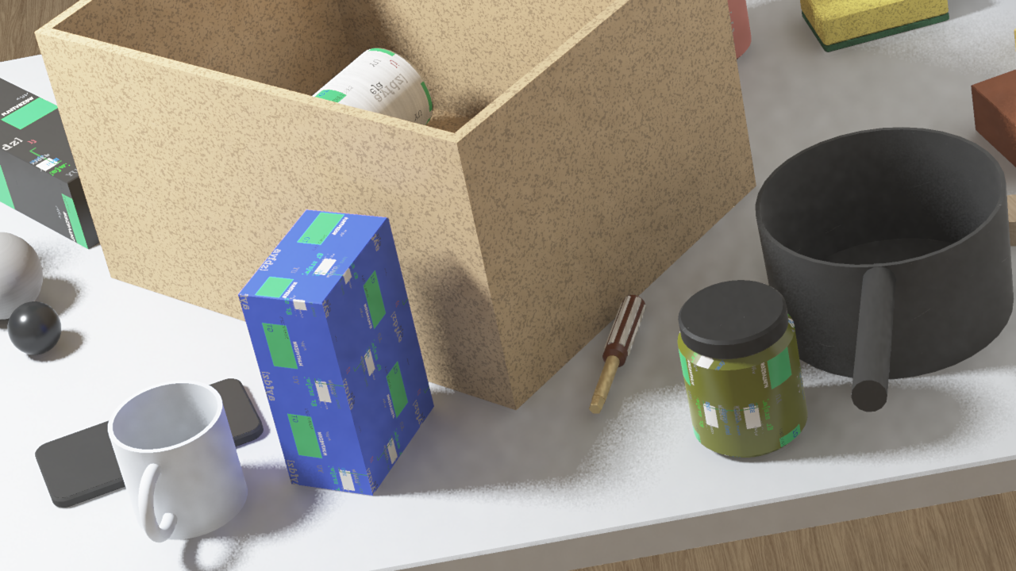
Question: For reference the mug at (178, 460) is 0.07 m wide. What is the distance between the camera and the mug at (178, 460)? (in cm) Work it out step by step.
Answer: True span ≈ 7.0 cm (given)
Edge pixels: (123, 477), (234, 442)
Apparent span = √((234 − 123)² + (477 − 442)²) = 116 px
Focal length ≈ 2920 px
Distance = focal length × true span / apparent span = 2920 × 7.0 / 116 = 176.2 cm
